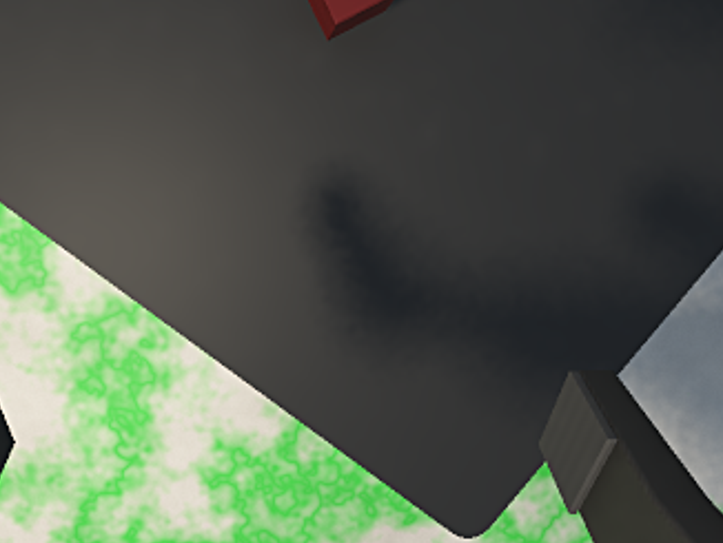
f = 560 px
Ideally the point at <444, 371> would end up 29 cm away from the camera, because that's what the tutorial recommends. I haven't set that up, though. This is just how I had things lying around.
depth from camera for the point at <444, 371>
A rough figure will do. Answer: roughly 34 cm
